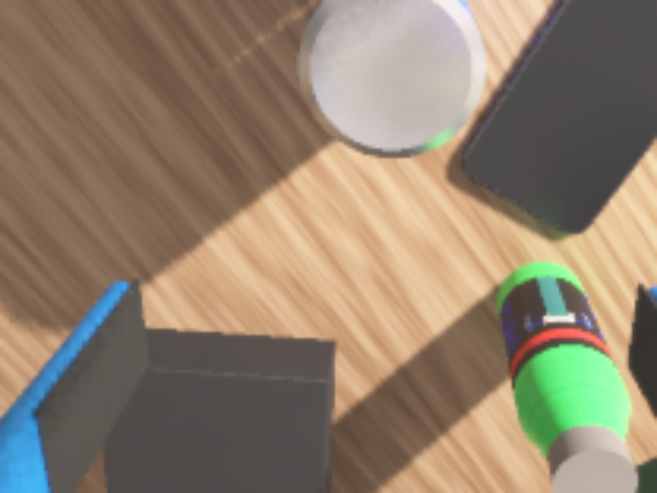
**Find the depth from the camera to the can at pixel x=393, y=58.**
7.3 in

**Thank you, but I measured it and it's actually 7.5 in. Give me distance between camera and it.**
7.5 in

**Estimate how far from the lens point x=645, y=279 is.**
14 in

